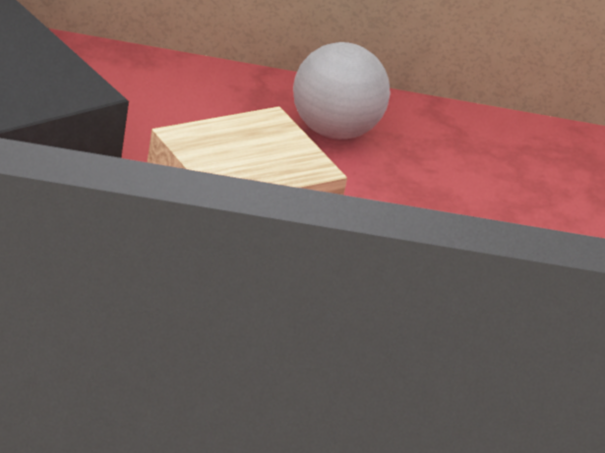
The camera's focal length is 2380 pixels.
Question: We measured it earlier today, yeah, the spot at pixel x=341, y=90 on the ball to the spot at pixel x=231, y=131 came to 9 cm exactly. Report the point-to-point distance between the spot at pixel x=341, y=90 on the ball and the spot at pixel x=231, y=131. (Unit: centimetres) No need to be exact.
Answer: 9 cm

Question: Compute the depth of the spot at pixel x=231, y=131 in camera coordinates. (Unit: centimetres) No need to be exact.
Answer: around 97 cm

